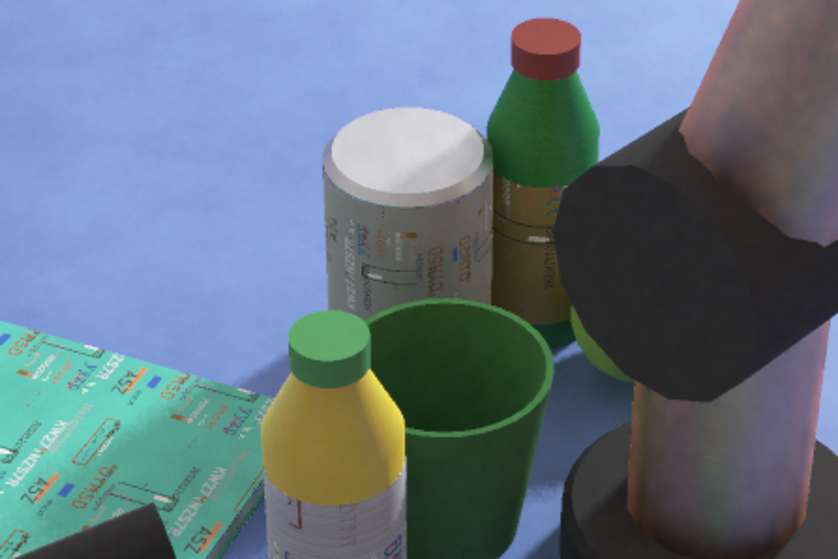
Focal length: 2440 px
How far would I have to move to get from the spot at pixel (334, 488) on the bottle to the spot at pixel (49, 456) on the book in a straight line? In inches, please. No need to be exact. ~8 in.
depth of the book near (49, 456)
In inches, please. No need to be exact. ~41 in.
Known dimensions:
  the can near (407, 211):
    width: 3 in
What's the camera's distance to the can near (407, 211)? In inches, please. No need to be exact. ~43 in.
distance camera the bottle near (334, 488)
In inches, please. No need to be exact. ~38 in.
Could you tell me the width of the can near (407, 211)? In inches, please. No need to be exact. 3 in.
